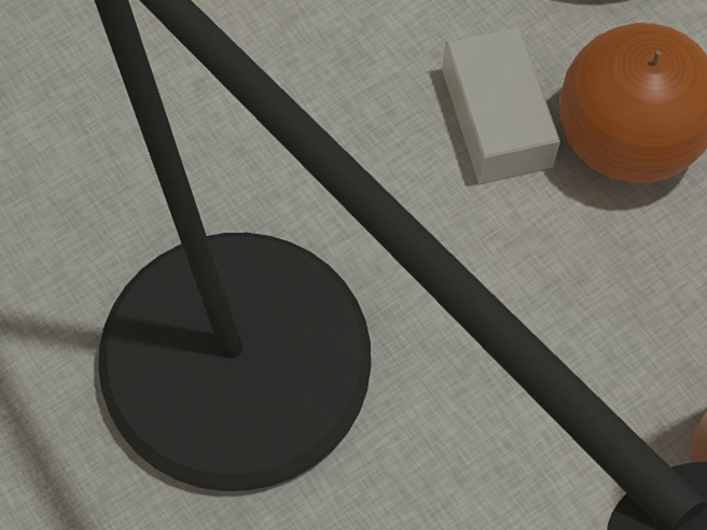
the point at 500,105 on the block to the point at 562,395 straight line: 17.7 inches
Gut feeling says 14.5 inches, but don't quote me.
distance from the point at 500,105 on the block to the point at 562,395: 17.7 inches
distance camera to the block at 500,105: 31.6 inches
